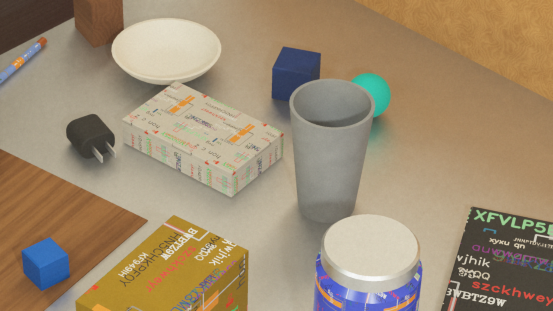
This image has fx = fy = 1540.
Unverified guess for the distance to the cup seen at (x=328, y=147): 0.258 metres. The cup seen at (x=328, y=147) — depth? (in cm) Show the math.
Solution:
Actual size ≈ 5.8 cm
Edges: (293, 143), (364, 157)
Apparent size = sqrt((364 - 293)^2 + (157 - 143)^2) = 72 px
Distance = focal length * actual size / apparent size = 1540 * 5.8 / 72 = 124.1 cm
